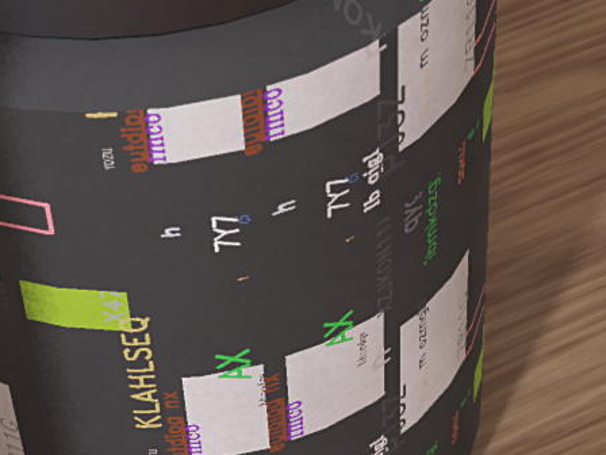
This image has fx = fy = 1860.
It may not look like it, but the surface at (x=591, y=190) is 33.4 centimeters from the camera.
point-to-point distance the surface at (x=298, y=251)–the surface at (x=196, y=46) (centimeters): 3.2
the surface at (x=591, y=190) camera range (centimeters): 33.4
